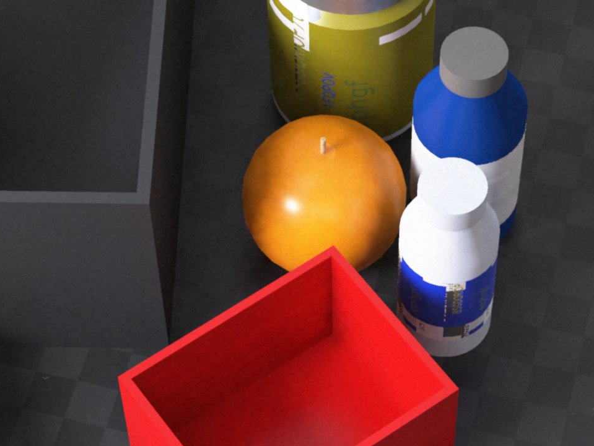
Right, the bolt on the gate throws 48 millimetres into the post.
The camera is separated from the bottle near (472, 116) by 945 millimetres.
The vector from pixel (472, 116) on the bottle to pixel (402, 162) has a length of 112 millimetres.
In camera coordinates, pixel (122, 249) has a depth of 926 millimetres.
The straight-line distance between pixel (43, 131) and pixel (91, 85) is 37 millimetres.
